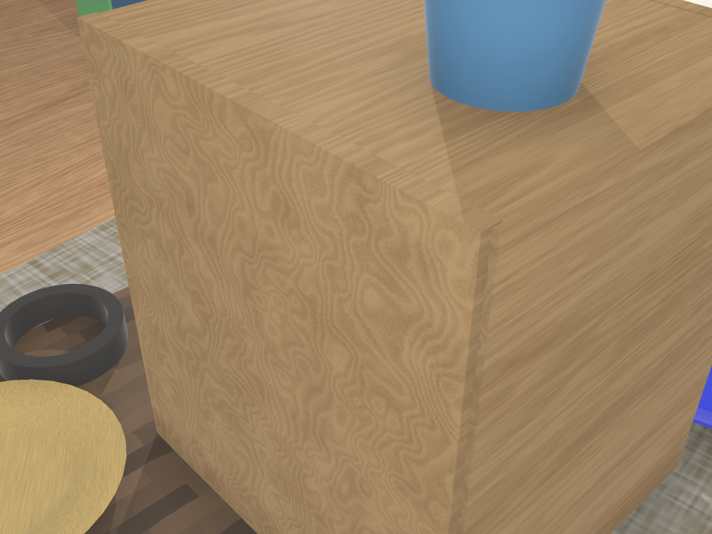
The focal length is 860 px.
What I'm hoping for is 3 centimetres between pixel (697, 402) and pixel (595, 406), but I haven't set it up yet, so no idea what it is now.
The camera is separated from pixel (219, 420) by 50 centimetres.
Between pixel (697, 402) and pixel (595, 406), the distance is 16 centimetres.
